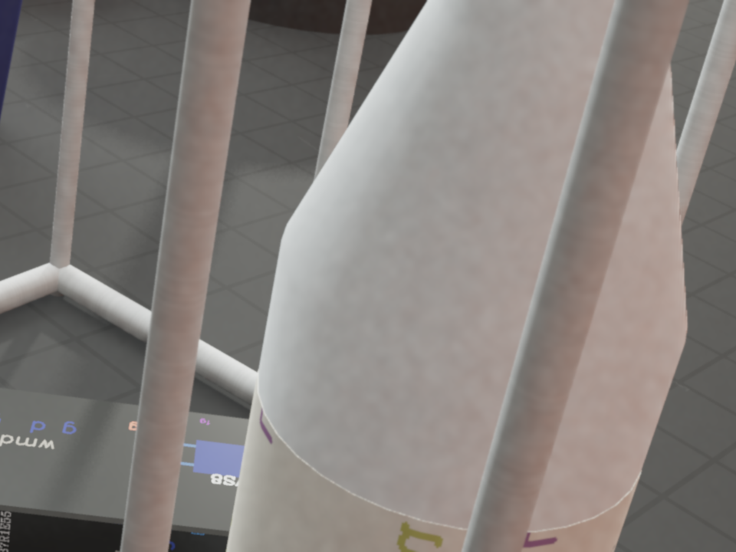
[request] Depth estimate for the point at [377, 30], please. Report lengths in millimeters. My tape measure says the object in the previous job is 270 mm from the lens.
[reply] I'd estimate 725mm.
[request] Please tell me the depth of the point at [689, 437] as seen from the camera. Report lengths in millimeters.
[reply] Depth: 434mm.
